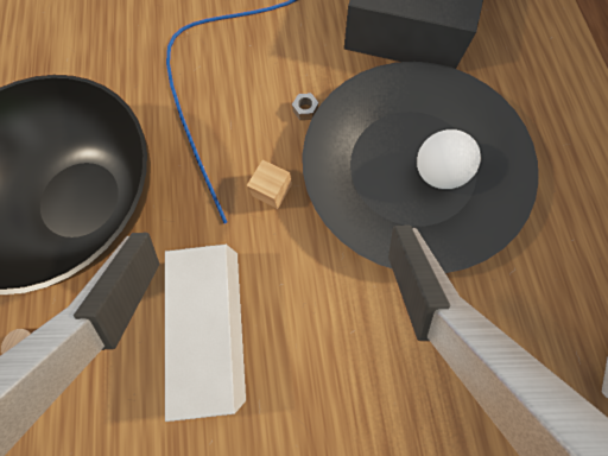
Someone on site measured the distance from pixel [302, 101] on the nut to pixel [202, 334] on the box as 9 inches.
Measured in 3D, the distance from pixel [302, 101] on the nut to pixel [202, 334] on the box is 9 inches.
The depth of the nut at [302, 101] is 13 inches.
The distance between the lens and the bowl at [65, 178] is 12 inches.
